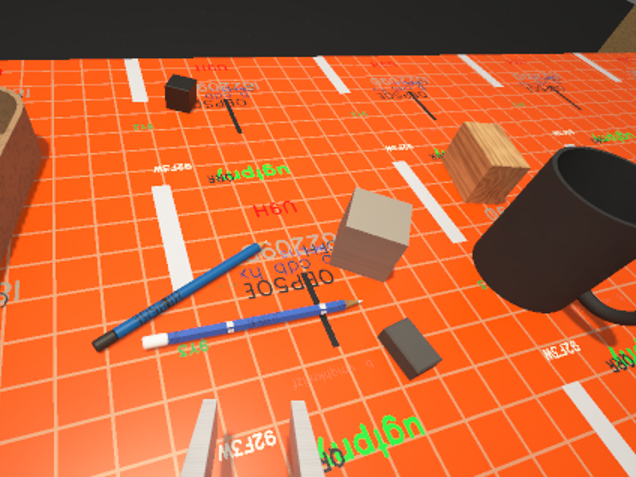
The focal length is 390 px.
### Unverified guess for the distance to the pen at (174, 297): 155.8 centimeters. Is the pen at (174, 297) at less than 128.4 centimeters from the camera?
yes

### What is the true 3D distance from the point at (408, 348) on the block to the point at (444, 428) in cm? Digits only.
4.9

